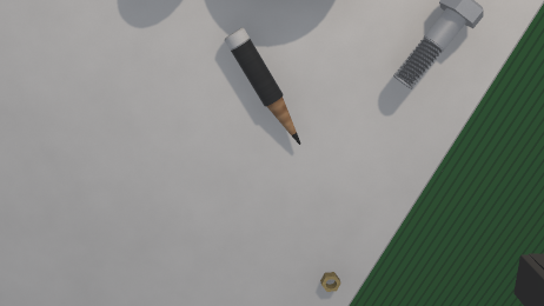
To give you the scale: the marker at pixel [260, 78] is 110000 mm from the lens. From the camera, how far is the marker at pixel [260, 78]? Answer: It looks closer to 359 mm, so I'd double-check that 110000 mm.
